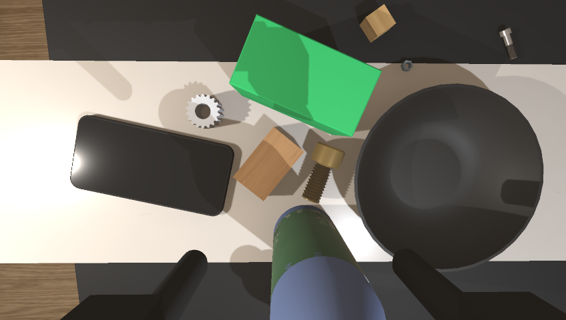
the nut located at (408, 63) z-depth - 11.6 in
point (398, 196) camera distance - 12.2 in
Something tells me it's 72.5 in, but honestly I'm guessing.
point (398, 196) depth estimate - 12.2 in
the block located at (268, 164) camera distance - 11.2 in
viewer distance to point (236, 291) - 12.7 in
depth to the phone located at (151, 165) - 11.7 in
